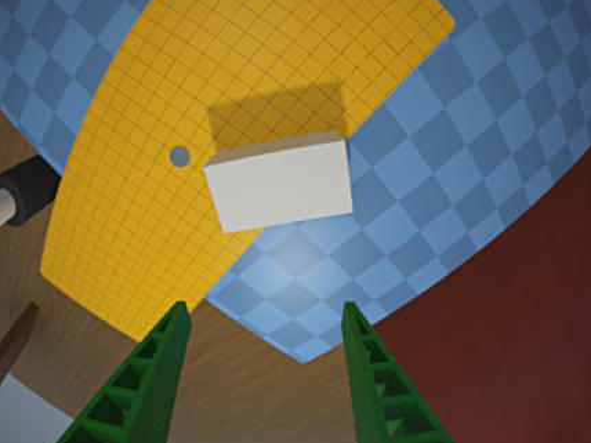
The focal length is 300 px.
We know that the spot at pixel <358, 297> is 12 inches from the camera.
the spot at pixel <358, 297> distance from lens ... 12 inches
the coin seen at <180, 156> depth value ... 9 inches
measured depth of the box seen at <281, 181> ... 7.9 inches
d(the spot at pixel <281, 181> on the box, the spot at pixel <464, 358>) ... 15.3 inches
